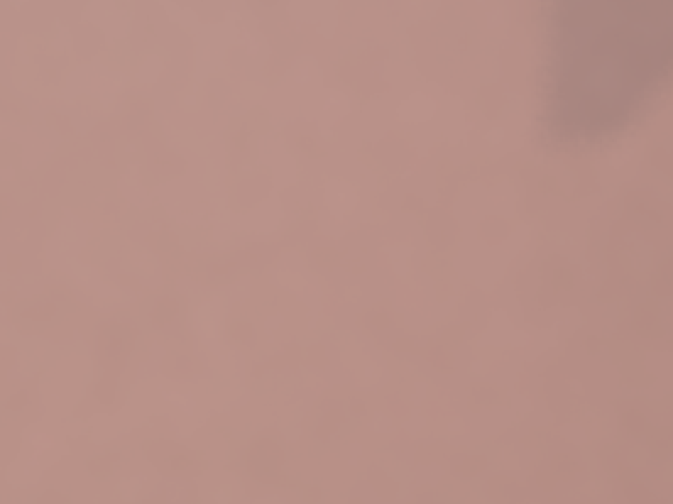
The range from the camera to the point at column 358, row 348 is 22 cm.
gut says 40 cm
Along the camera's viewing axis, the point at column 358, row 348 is 22 cm out.
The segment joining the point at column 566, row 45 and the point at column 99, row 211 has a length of 7 cm.
